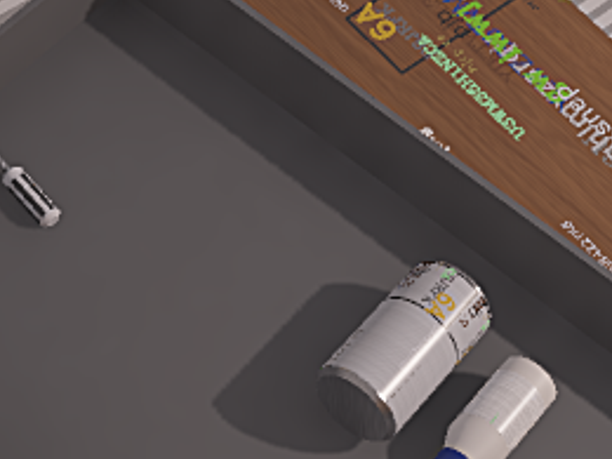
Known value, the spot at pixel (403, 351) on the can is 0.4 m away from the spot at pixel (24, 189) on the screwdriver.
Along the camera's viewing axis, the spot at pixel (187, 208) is 2 m out.
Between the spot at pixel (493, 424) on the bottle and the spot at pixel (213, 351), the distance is 0.3 m.
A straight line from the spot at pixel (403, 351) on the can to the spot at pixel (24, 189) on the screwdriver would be 0.4 m long.
